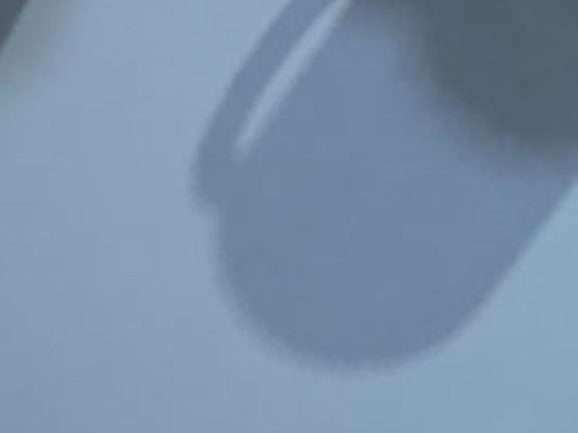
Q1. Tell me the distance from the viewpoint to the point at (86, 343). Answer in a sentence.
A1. In camera coordinates, the point at (86, 343) has a depth of 283 mm.

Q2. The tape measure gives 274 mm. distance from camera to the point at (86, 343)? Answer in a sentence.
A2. The range from the camera to the point at (86, 343) is 274 mm.

